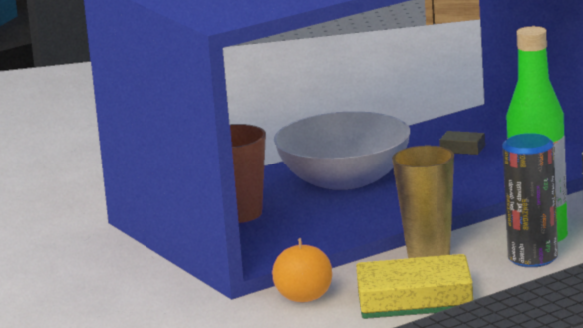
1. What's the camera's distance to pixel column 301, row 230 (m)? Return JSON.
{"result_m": 2.77}
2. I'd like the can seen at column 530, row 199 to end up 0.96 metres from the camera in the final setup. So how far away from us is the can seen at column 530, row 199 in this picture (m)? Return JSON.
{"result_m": 2.63}
